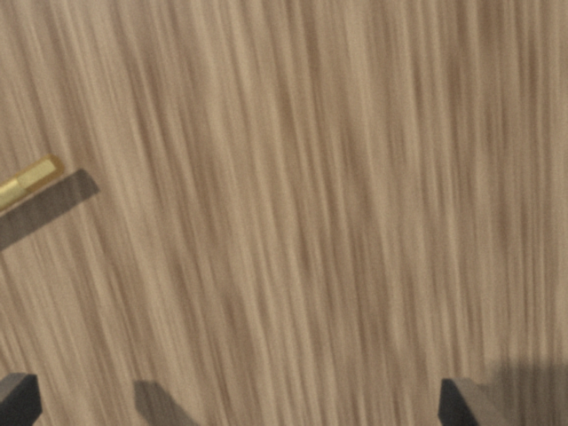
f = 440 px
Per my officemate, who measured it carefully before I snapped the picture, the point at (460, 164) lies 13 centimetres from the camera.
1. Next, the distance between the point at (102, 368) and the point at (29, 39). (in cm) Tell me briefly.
10.5 centimetres
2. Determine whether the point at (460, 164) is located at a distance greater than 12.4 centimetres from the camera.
yes
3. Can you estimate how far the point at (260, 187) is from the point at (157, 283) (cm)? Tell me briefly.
Straight line: 4.6 centimetres.
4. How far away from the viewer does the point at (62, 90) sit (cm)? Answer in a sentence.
It's 12.6 centimetres away.
